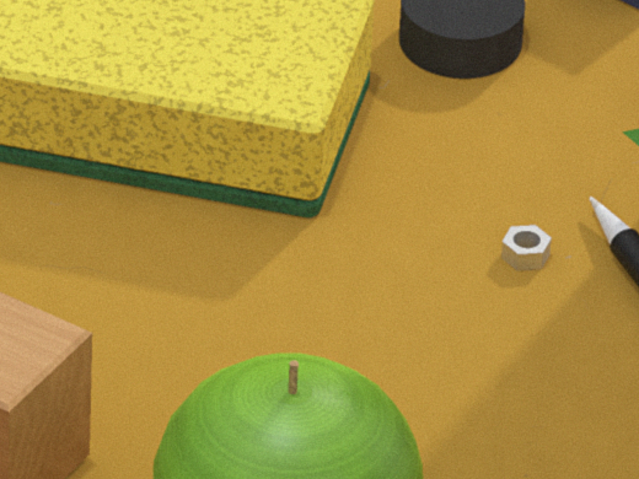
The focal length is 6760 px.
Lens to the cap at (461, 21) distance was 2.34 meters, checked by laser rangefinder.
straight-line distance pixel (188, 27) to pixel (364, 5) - 0.06 meters
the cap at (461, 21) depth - 2.34 meters
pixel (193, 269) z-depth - 2.26 meters
